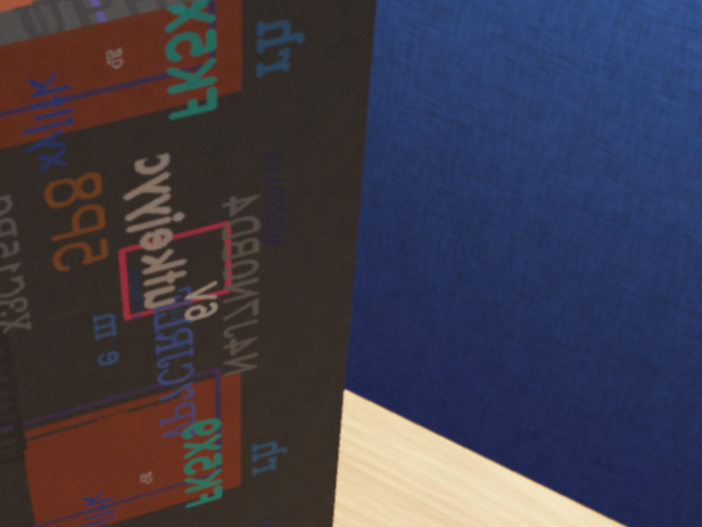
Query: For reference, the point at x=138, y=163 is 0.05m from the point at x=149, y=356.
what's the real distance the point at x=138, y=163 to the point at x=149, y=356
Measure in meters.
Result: 0.05m.
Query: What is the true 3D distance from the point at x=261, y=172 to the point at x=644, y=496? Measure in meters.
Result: 0.75m.
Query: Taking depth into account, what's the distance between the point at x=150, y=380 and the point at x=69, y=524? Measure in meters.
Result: 0.04m.
